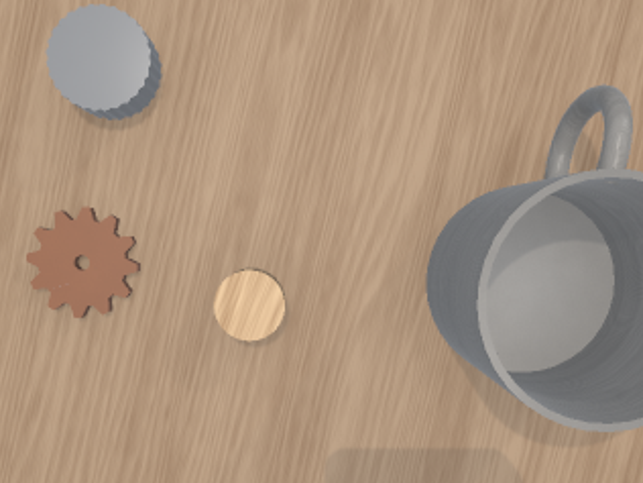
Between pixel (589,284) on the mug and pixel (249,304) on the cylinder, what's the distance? My estimate is 16.1 centimetres.
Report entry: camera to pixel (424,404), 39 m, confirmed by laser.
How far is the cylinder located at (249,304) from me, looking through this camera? The depth is 36.6 centimetres.
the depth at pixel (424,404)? Roughly 39.2 centimetres. The 39 m figure must have the wrong number or unit.
